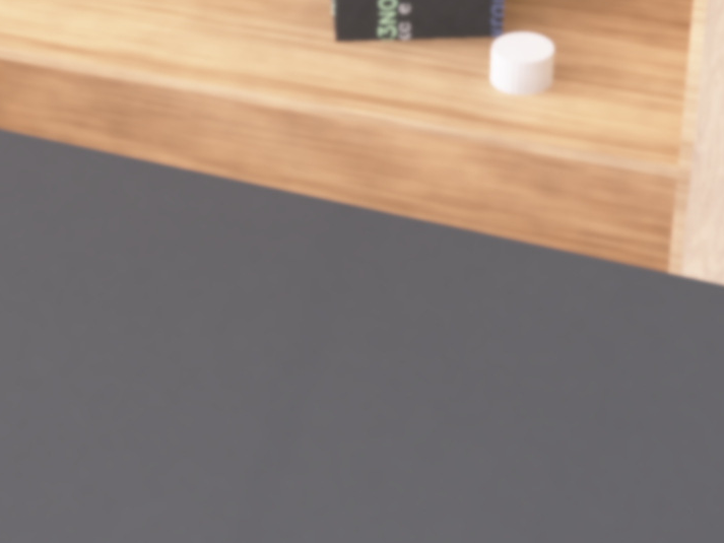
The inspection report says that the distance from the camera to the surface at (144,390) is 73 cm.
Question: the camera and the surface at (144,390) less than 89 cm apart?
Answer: Yes.

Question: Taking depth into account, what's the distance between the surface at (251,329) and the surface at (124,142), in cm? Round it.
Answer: ~81 cm.

